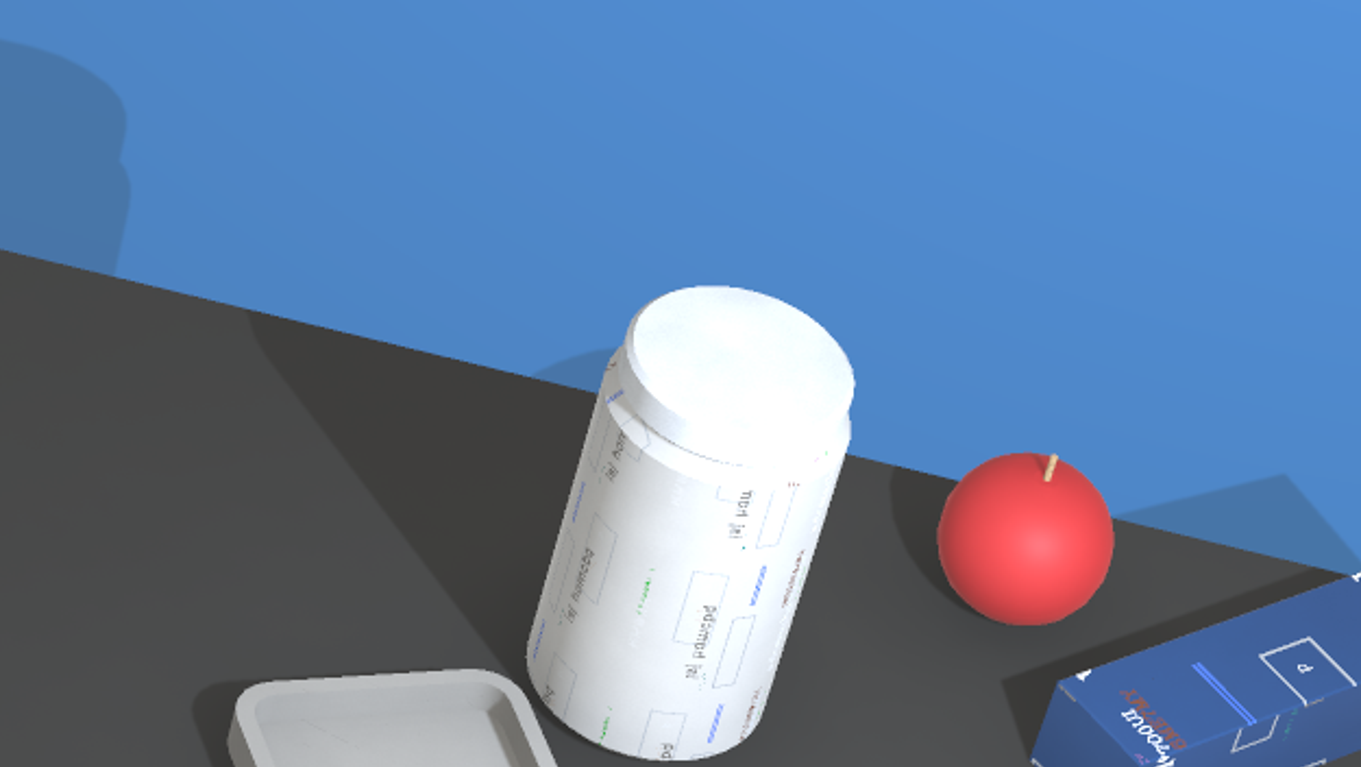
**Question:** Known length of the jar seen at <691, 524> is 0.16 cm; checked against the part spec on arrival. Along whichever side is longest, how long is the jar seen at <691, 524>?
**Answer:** That 0.16 cm doesn't fit this picture. I'd estimate 0.16 m.

